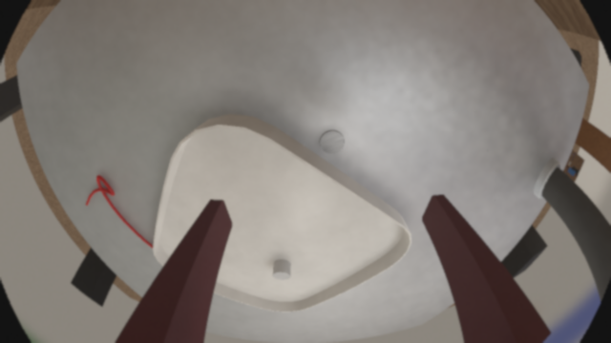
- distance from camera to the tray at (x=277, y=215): 20.4 centimetres
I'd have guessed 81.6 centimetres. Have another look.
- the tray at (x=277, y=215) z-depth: 20.4 centimetres
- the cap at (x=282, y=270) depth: 23.6 centimetres
